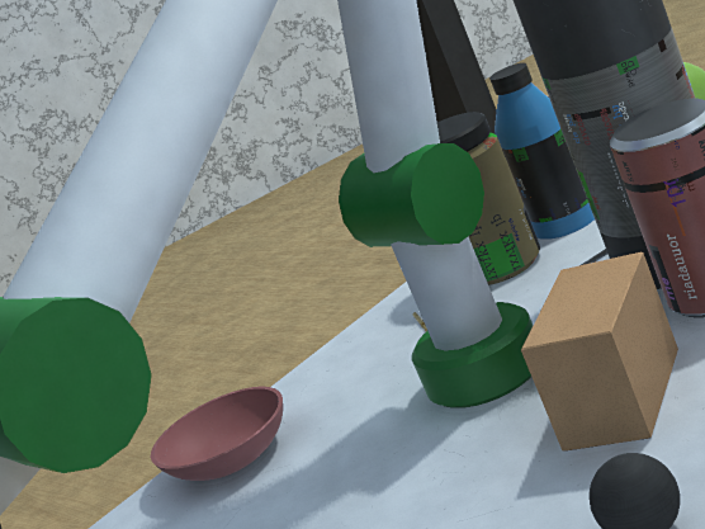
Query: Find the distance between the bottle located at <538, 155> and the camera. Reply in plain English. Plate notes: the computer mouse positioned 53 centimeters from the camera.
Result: 102 centimeters or so.
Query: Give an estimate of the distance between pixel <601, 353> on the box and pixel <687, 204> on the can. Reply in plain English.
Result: Straight line: 13 centimeters.
